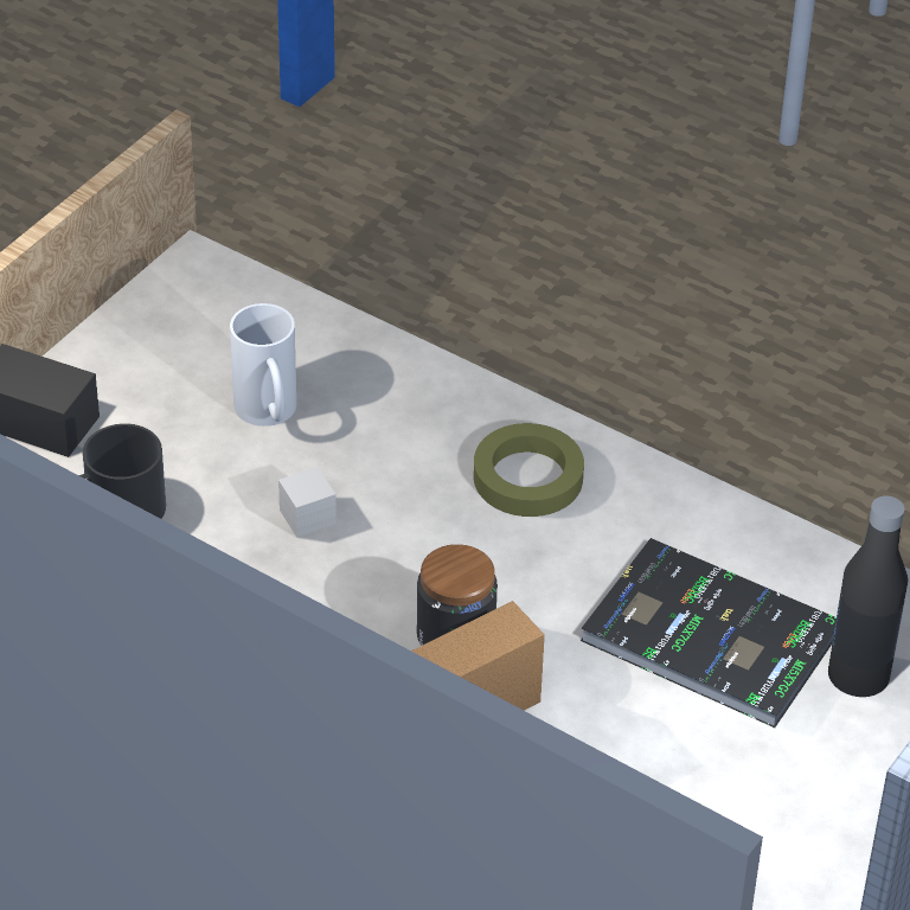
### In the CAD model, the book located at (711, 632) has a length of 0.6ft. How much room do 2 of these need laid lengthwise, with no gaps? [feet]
1.2ft

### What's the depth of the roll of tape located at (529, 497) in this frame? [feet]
8.3ft

